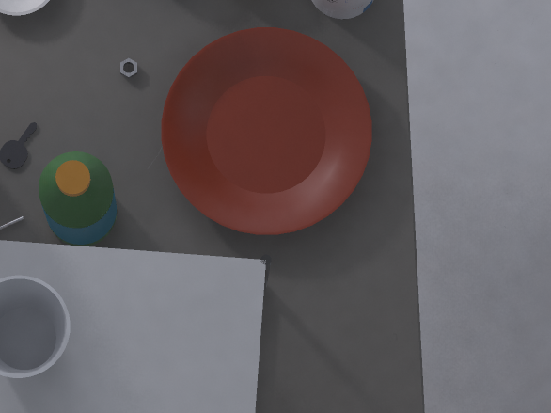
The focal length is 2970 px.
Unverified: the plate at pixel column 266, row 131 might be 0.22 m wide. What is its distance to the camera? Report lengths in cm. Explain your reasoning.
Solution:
Real size ≈ 19.7 cm
Edges: (161, 131), (371, 131)
Size in the image = 371 − 161 = 210 px
Distance = focal length × real size ÷ size in the image = 2970 × 19.7 ÷ 210 = 278.6 cm
